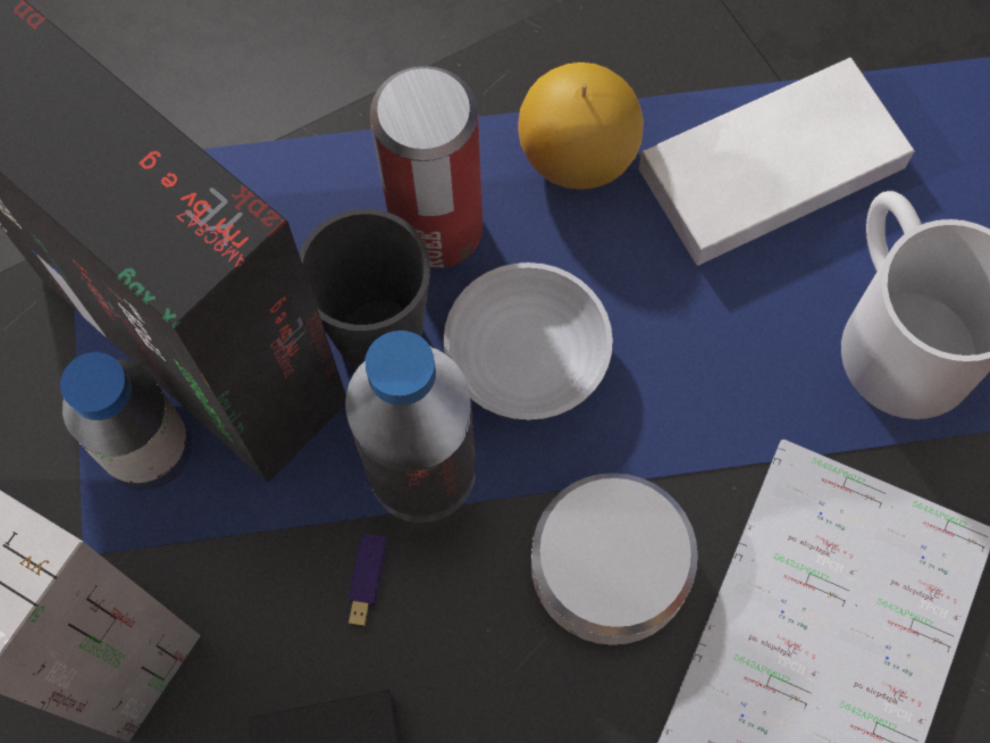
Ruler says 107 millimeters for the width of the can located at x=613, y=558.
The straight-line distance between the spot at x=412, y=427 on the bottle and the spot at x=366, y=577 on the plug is 173 millimeters.
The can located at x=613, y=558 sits 892 millimeters from the camera.
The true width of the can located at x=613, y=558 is 107 millimeters.
